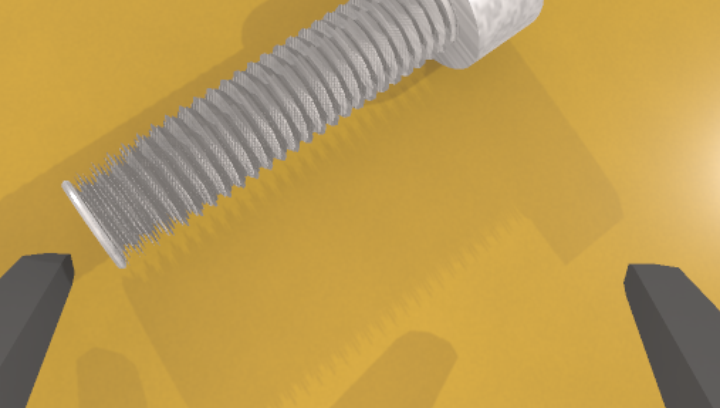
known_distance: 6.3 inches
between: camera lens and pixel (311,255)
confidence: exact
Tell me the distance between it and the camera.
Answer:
6.3 inches
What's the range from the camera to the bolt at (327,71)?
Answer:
roughly 5.7 inches
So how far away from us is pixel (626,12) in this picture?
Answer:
roughly 7.3 inches
